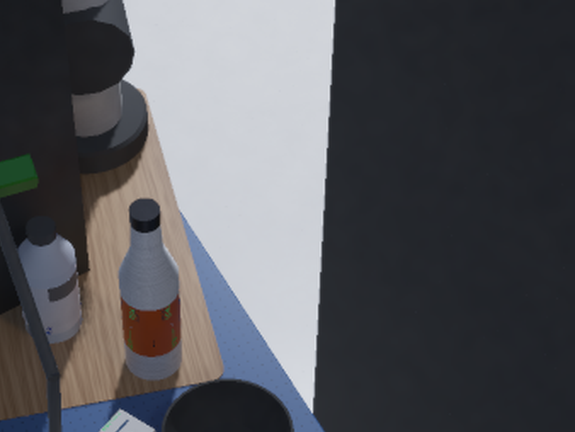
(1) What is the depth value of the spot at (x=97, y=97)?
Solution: 1.93 m
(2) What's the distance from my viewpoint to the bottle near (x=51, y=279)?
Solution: 1.74 m
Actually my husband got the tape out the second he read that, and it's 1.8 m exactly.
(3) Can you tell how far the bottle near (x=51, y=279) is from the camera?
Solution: 1.8 m
